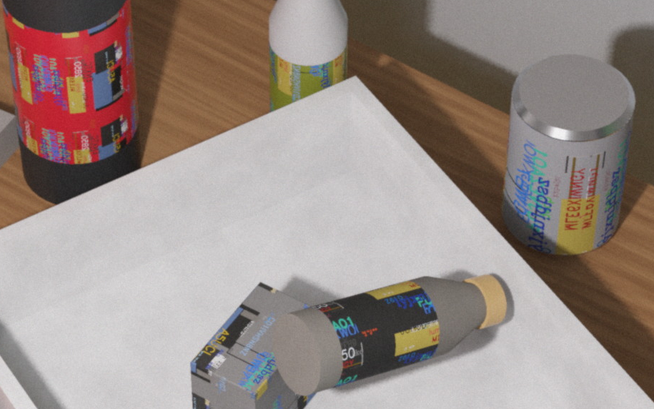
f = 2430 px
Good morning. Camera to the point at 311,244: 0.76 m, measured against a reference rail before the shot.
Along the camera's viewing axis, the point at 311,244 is 0.76 m out.
